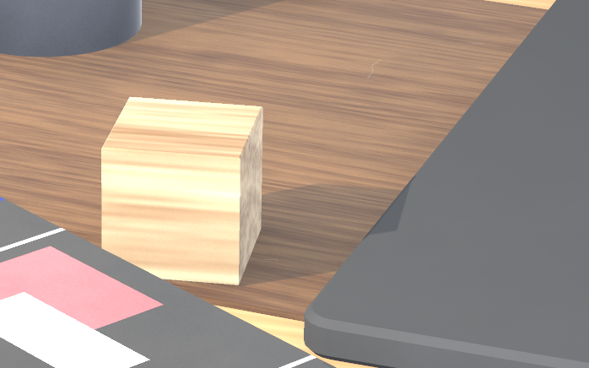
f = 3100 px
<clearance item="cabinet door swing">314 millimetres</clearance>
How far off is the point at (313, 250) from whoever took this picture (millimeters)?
900 millimetres
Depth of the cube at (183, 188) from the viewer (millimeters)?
867 millimetres
